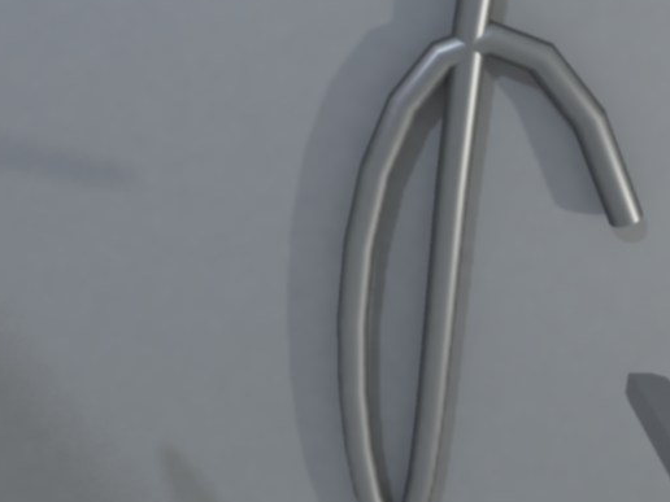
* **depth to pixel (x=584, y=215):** 14 centimetres
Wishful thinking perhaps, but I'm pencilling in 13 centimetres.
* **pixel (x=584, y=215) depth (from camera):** 14 centimetres
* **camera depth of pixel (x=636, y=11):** 13 centimetres
